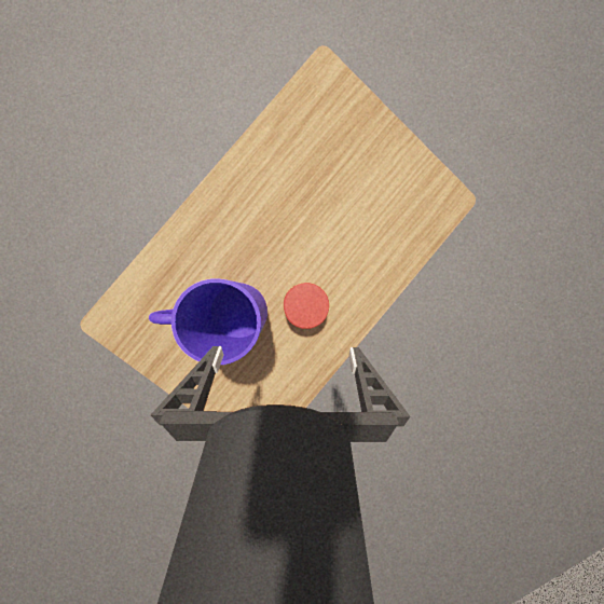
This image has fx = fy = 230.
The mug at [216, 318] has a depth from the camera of 0.284 m.
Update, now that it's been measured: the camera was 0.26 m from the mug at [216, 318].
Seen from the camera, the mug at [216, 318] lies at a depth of 0.26 m.
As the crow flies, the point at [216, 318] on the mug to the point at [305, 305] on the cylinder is 0.105 m.
